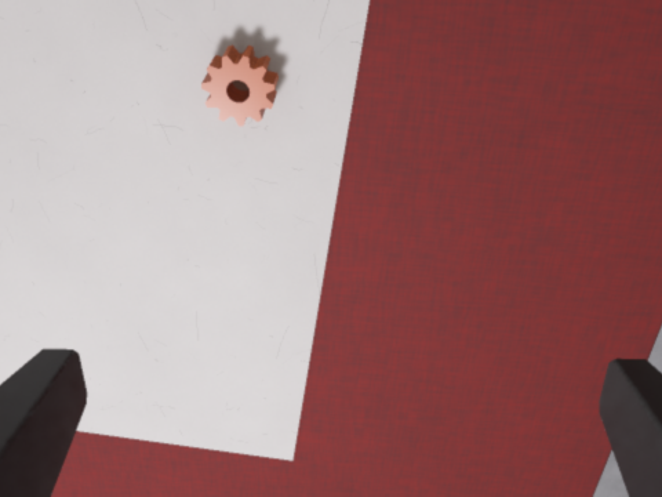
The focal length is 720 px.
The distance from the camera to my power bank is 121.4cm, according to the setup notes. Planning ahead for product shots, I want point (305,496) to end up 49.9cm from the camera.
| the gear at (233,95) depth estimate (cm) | 28.9 |
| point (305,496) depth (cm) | 43.8 |
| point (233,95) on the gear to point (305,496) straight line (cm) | 26.1 |
